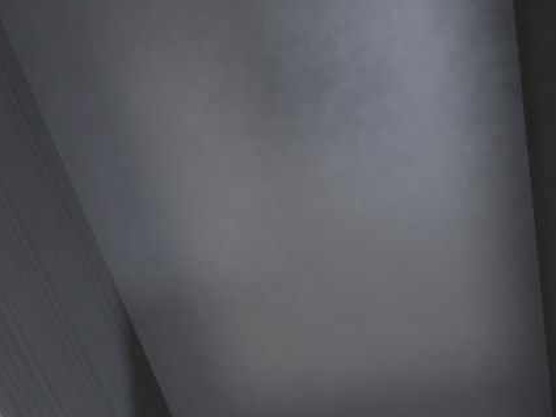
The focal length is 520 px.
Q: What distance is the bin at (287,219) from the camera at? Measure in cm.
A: Approximately 21.7 centimeters.
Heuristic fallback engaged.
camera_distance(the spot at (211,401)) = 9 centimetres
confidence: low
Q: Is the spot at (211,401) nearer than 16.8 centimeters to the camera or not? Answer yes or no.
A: No.
